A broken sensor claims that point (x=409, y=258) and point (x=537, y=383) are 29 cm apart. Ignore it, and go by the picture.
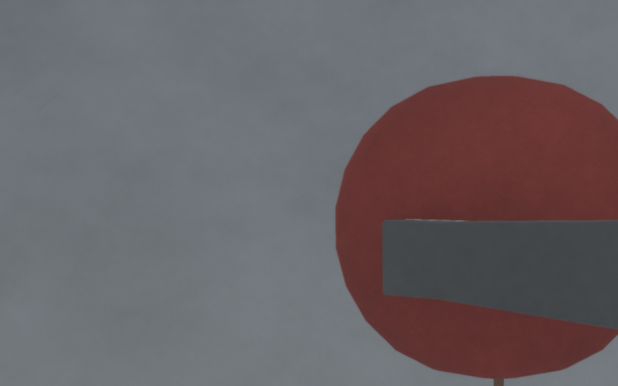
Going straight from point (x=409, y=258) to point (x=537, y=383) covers 34.9 cm.
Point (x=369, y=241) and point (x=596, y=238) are 9 cm apart.
